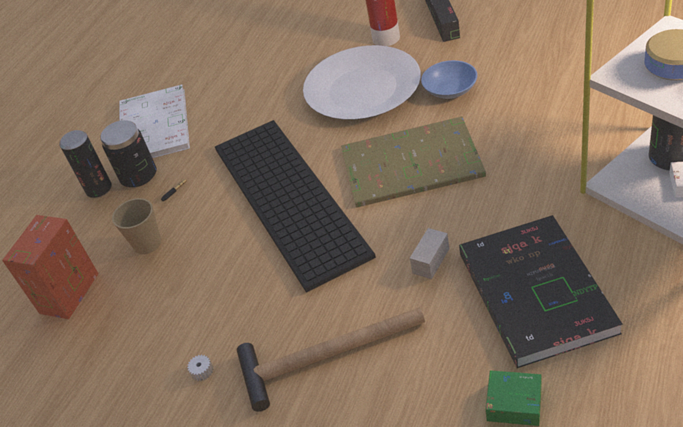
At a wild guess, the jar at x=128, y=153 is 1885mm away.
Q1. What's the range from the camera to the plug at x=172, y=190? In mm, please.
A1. roughly 1603 mm

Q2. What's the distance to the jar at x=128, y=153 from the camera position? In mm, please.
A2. roughly 1580 mm

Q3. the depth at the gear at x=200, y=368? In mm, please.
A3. roughly 1290 mm

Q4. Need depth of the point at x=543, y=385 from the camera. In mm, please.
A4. roughly 1188 mm

